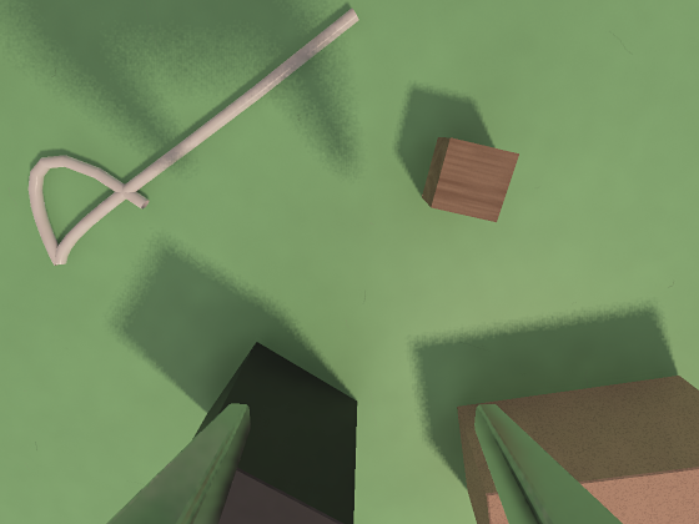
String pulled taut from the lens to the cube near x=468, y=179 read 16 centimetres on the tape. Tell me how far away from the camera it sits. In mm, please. 160 millimetres
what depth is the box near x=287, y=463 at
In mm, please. 162 millimetres
